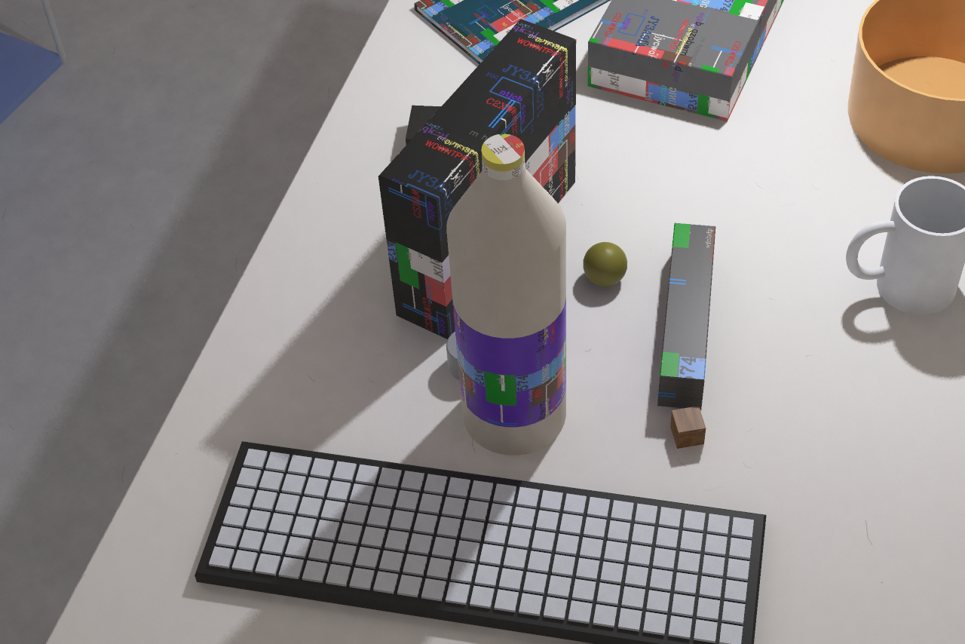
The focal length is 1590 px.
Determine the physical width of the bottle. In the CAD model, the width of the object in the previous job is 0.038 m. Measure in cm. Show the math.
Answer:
Depth ≈ 119.4 cm
Edge pixels: (452, 294), (565, 294)
Apparent size = 565 − 452 = 113 px
Actual size = depth × apparent size ÷ focal length = 119.4 × 113 ÷ 1590 = 8.5 cm
